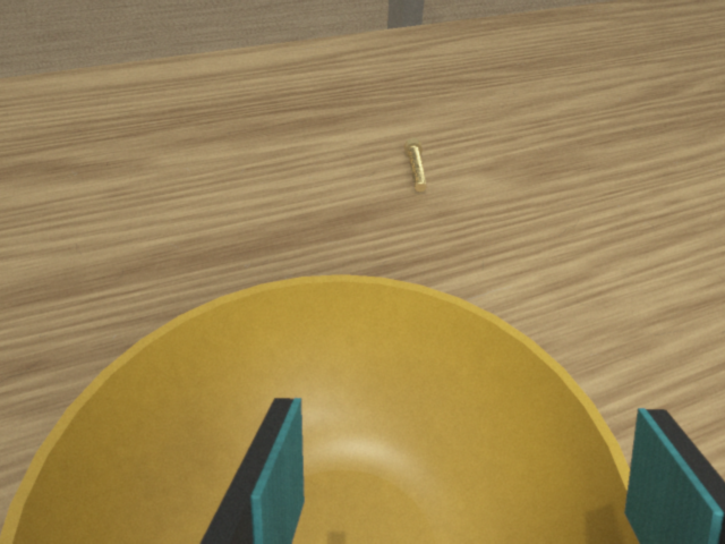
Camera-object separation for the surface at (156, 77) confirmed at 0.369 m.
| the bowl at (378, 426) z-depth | 0.197 m |
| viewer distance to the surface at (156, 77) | 0.369 m |
